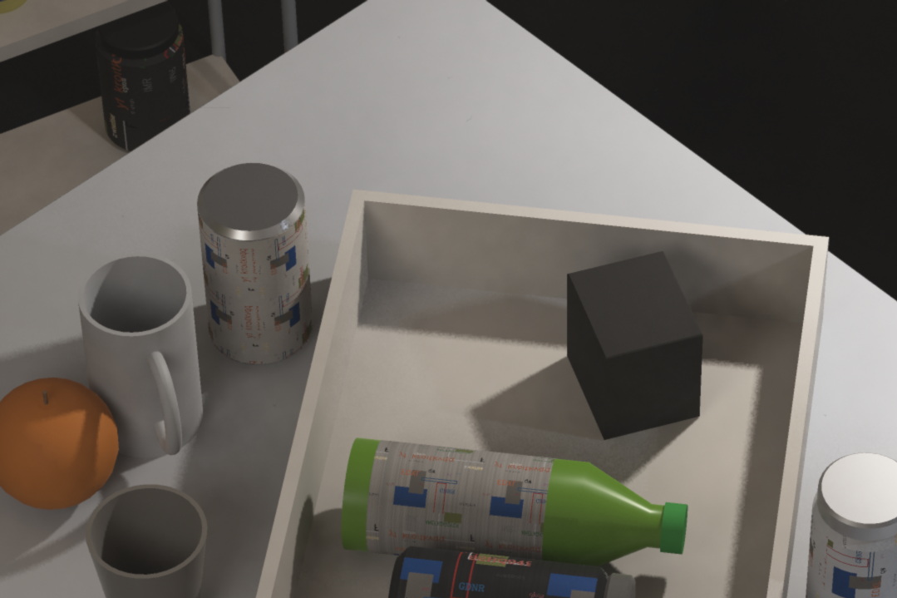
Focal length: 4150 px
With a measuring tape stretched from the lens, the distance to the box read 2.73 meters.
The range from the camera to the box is 2.73 meters.
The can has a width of 0.07 meters.
